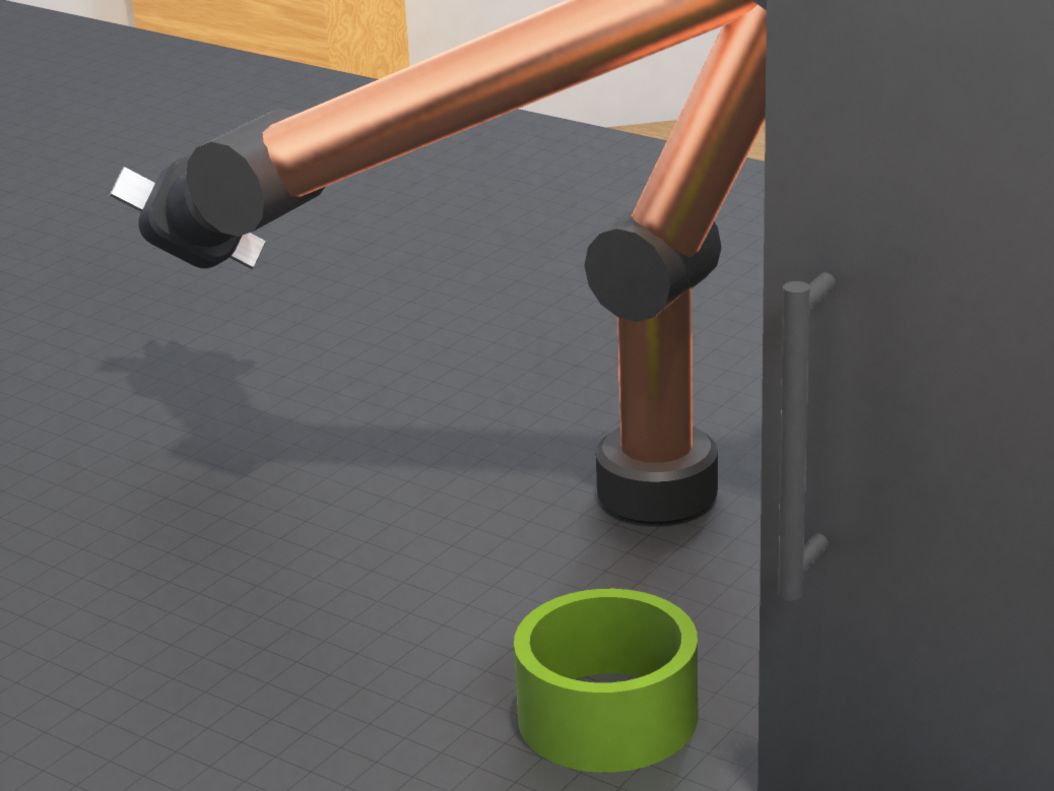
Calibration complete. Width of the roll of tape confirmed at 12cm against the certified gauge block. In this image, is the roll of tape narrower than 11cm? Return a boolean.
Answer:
False
